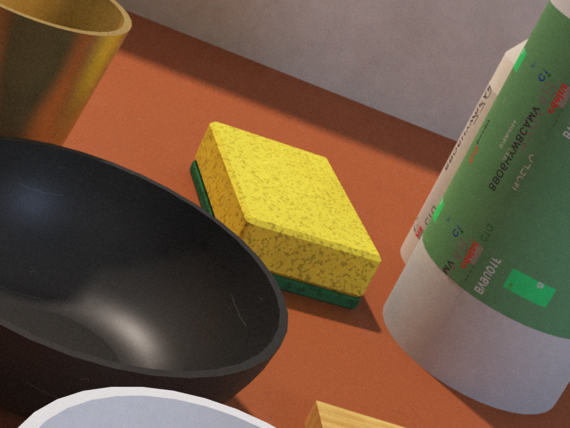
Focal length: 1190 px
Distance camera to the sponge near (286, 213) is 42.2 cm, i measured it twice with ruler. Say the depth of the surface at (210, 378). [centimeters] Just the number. 27.5
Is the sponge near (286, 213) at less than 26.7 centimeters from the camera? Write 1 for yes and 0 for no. 0
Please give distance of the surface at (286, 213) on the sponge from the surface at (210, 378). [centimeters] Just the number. 15.3
